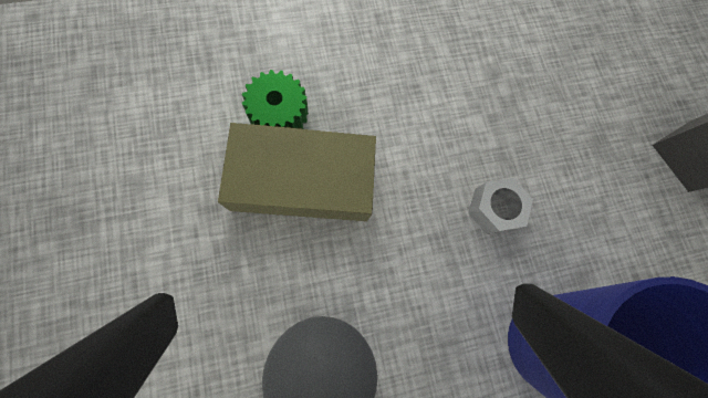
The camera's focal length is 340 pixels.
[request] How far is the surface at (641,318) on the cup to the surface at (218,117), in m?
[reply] 0.277
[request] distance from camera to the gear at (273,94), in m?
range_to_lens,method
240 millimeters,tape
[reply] 0.24
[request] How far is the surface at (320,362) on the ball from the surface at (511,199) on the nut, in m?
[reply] 0.173
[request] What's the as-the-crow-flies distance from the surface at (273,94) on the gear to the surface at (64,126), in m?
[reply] 0.15
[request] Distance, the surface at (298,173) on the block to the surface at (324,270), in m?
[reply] 0.069
